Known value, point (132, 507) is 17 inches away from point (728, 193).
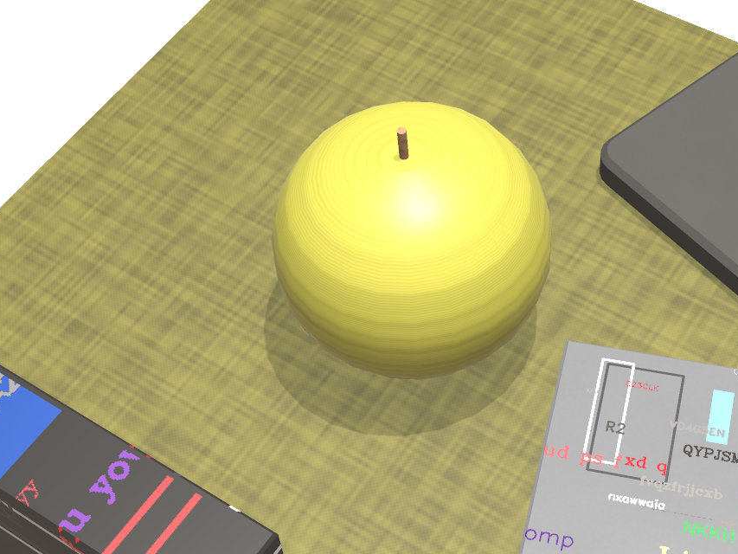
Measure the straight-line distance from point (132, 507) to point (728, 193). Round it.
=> 17 inches.
